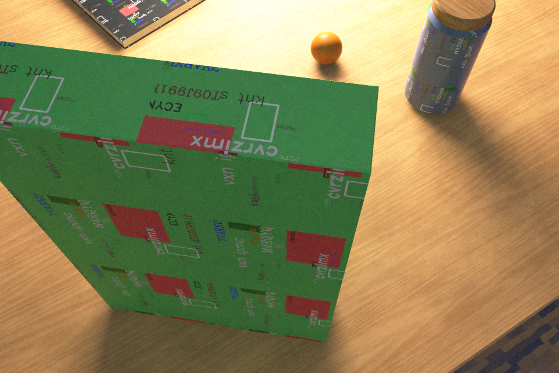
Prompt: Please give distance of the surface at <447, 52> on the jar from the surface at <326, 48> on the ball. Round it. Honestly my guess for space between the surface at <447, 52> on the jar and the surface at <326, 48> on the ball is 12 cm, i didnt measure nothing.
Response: approx. 16 cm

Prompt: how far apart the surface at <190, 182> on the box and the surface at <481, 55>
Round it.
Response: approx. 54 cm

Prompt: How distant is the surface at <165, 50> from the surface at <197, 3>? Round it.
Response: approx. 9 cm

